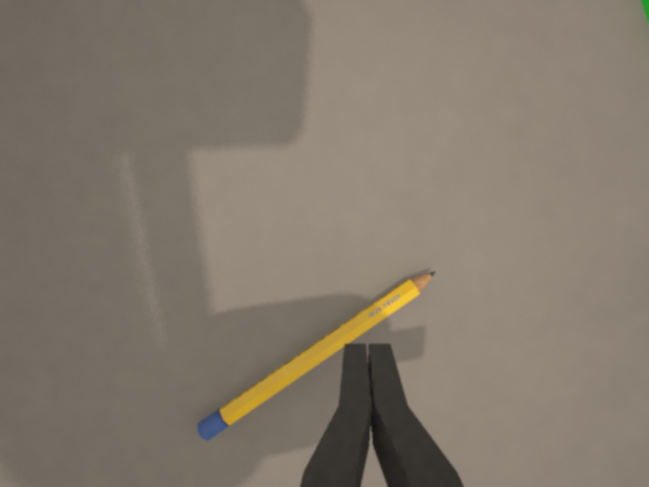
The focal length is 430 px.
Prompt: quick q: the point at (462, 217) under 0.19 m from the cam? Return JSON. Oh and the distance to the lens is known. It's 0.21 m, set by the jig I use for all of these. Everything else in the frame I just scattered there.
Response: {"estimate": false}

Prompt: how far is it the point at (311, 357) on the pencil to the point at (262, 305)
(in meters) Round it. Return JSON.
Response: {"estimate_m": 0.03}

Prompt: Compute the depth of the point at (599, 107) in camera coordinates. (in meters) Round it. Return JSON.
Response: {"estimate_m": 0.21}

